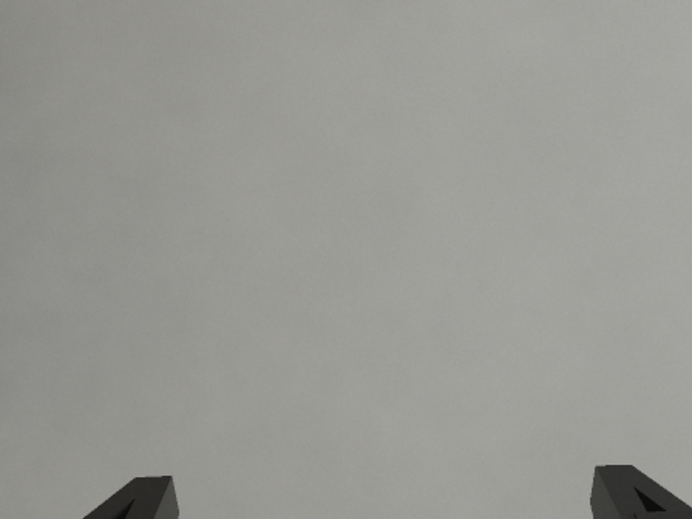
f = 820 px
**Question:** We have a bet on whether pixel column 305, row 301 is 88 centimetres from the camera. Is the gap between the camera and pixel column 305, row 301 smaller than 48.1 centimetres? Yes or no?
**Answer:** Yes

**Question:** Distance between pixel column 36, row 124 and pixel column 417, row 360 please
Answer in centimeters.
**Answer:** Around 15.4 centimetres

